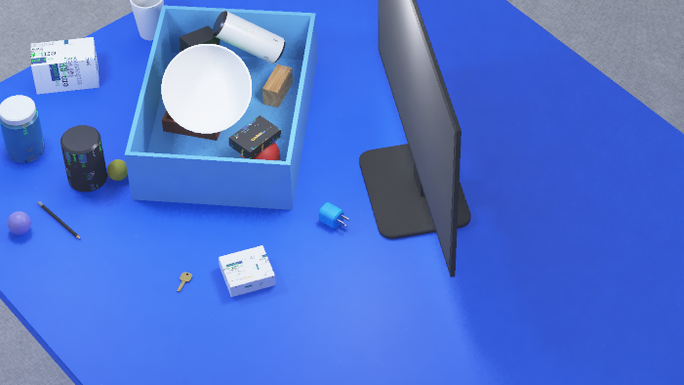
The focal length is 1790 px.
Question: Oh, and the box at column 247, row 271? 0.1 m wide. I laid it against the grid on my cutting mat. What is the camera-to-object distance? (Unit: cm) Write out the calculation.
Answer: Real size ≈ 10.0 cm (as stated)
Edges: (223, 277), (269, 264)
Apparent size = √((269 − 223)² + (277 − 264)²) = 48 px
Distance = focal length × real size ÷ apparent size = 1790 × 10.0 ÷ 48 = 372.9 cm
